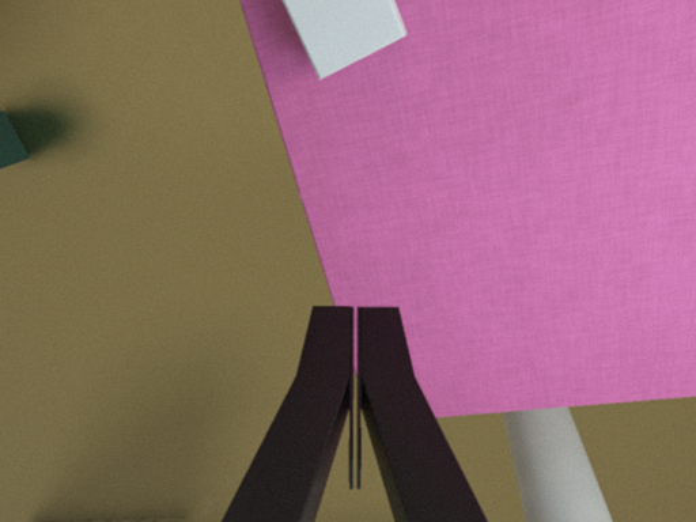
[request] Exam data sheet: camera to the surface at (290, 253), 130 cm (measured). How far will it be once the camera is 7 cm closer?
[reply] 123 cm
